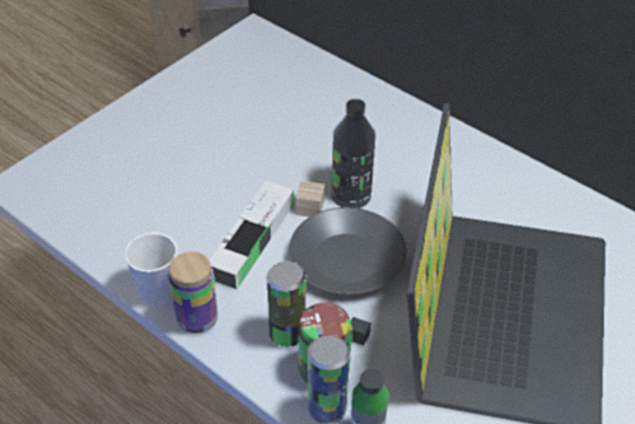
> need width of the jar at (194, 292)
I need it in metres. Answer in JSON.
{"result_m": 0.058}
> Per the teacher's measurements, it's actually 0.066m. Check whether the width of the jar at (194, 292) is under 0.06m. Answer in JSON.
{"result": false}
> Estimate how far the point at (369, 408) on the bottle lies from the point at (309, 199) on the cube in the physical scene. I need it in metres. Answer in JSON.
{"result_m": 0.487}
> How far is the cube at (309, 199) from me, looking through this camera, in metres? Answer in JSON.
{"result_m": 1.687}
